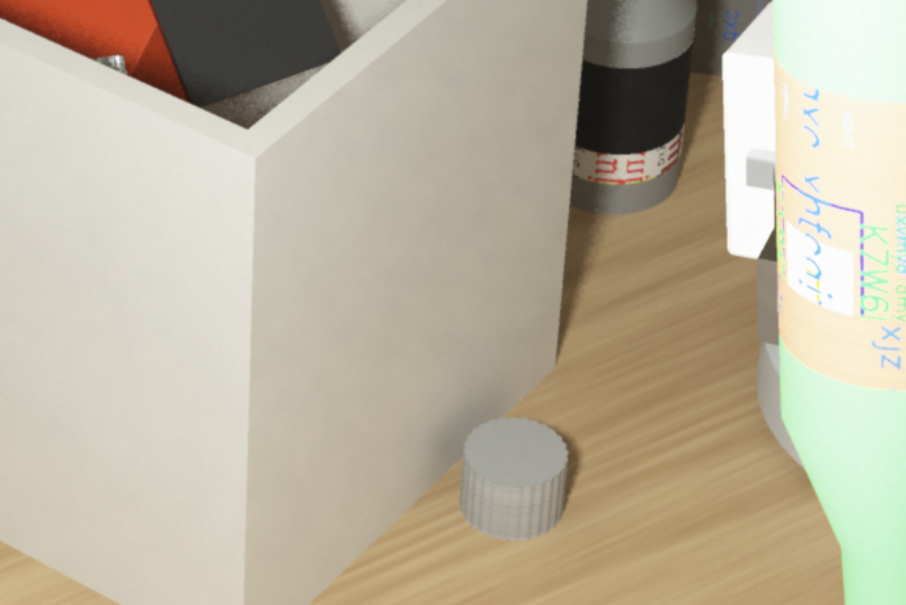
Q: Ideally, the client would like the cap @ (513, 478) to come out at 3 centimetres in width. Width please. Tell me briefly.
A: roughly 4 centimetres
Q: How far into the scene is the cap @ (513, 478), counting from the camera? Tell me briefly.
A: 140 centimetres from the camera.
